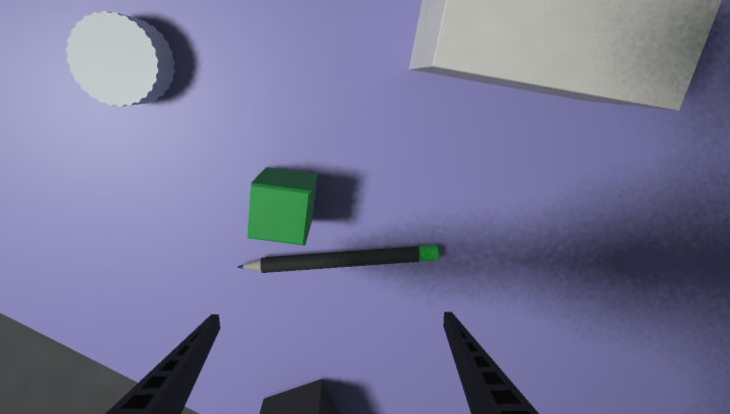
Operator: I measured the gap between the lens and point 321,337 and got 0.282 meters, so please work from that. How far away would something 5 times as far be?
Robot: 1.41 meters.
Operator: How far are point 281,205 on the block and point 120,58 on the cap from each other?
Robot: 0.109 meters.
